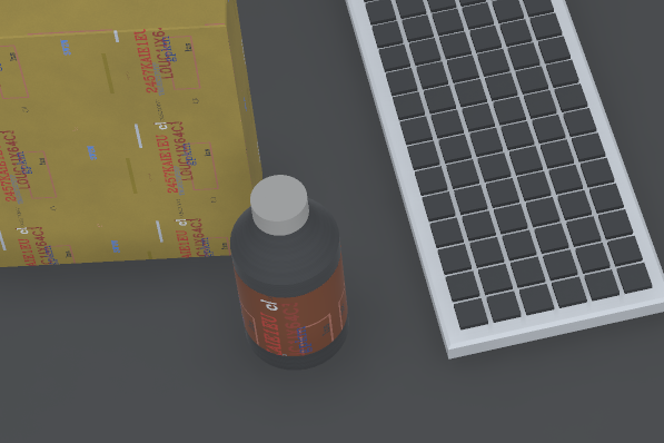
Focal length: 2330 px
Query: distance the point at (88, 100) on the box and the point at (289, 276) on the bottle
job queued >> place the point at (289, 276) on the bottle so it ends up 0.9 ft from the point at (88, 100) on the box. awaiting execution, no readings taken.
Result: approx. 0.5 ft
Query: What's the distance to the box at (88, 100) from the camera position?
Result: approx. 4 ft
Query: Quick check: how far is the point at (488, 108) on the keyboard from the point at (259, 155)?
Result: approx. 0.5 ft
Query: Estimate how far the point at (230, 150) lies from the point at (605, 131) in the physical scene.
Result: approx. 0.8 ft
